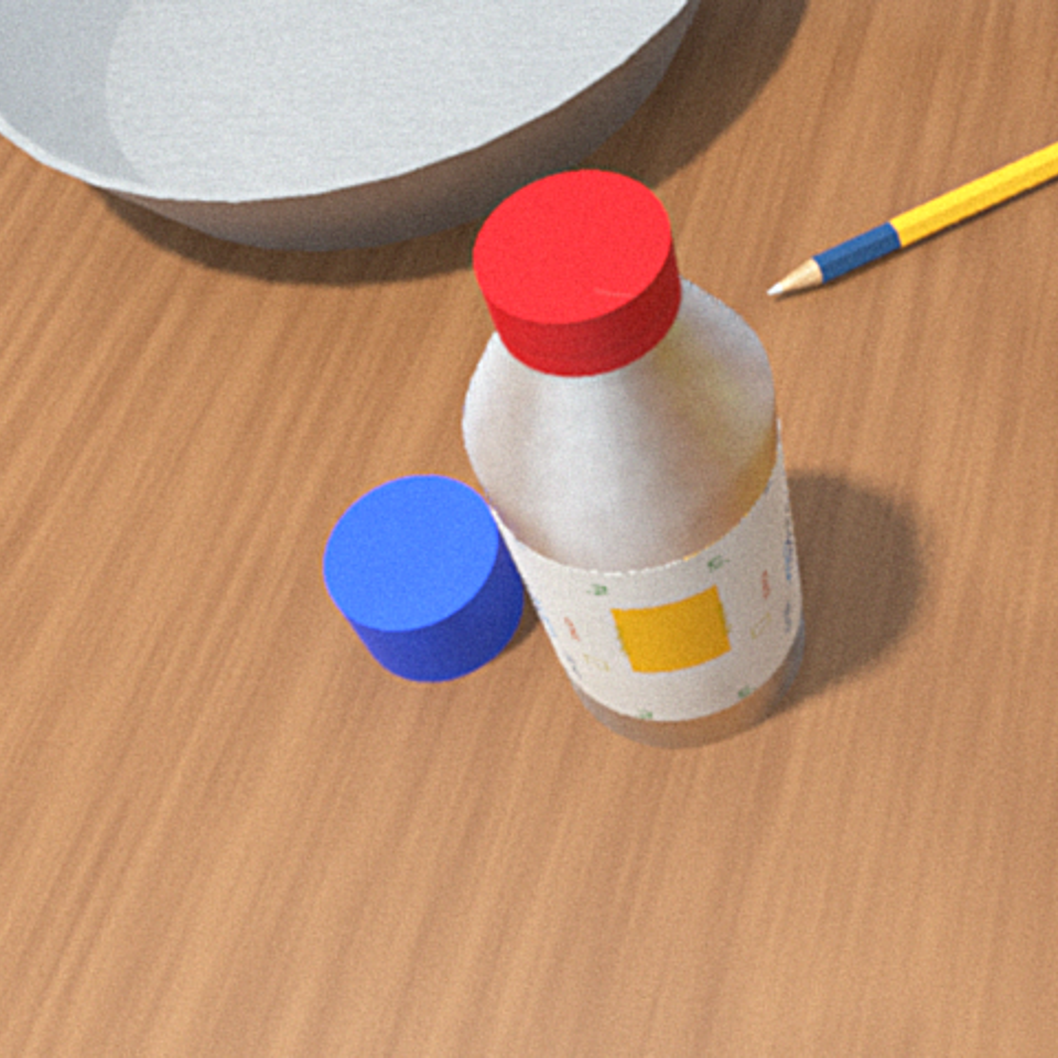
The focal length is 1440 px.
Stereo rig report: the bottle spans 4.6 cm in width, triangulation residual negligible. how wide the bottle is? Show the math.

True size ~ 4.6 cm (your figure)
No estimate is needed, so the answer is 4.6 cm.
